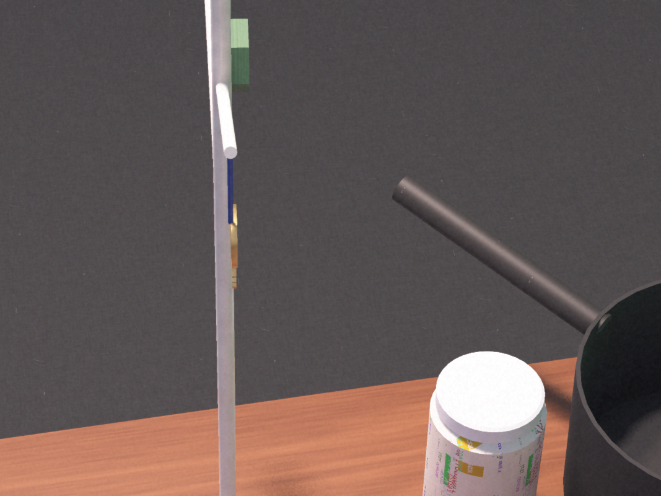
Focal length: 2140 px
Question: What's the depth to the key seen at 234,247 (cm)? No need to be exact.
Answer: Close to 104 cm.

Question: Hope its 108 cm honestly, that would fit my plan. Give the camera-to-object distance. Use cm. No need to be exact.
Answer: About 104 cm from the camera.

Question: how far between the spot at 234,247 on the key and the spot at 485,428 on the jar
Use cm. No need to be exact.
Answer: Looks like 36 cm.

